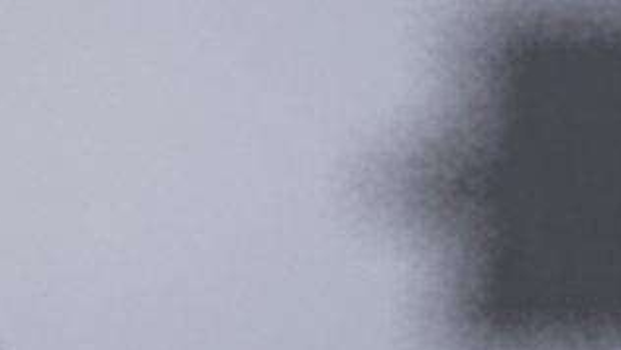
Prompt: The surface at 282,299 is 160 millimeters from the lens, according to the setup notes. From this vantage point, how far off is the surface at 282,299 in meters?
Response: 0.16 m

